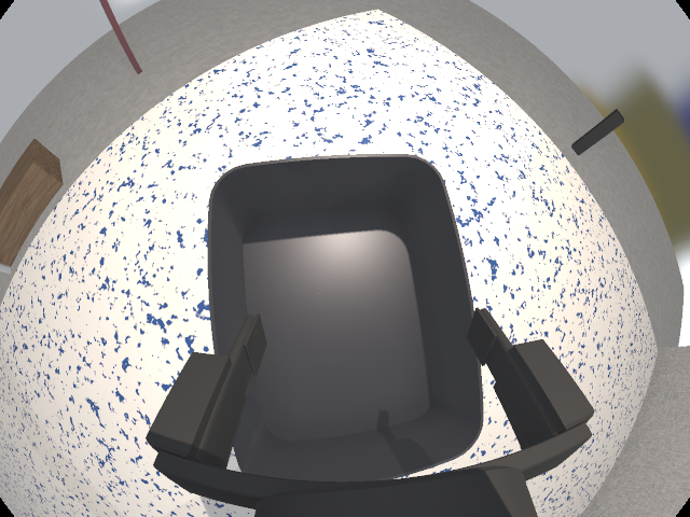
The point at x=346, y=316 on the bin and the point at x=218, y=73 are 39.6 centimetres apart.
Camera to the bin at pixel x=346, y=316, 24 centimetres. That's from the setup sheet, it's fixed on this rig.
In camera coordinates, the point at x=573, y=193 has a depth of 33.2 centimetres.
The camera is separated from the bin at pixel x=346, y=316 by 24 centimetres.
